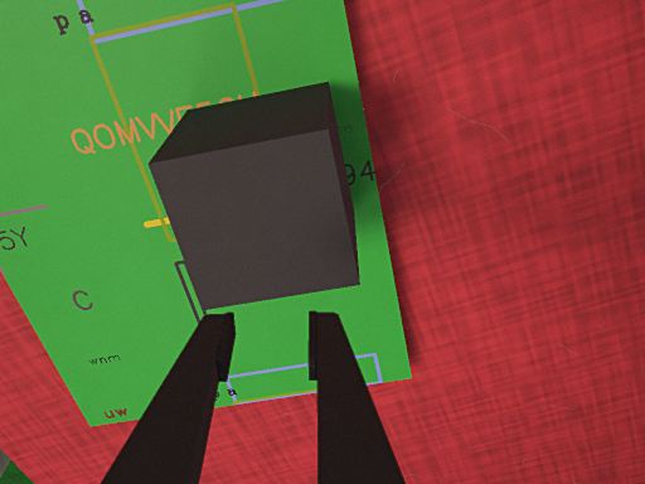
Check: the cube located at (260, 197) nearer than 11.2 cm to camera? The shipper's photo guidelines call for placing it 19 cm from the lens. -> No.
